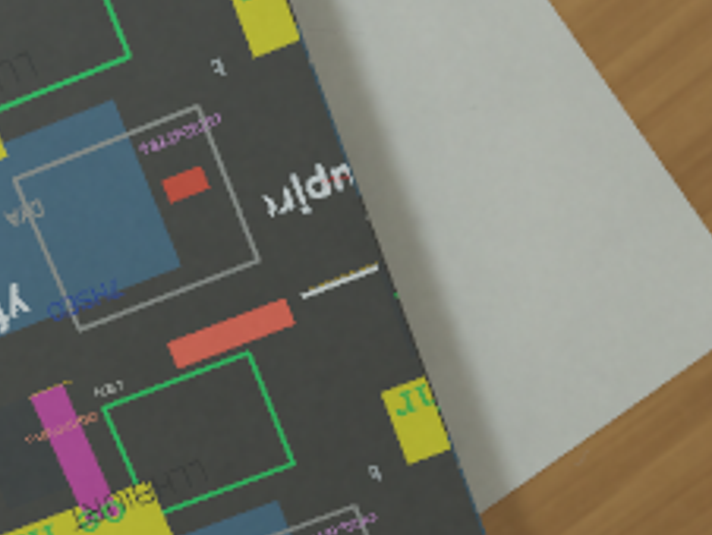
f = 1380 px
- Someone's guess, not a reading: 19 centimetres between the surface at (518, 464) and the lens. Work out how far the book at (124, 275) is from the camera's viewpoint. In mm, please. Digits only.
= 387
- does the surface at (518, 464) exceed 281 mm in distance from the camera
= Yep.
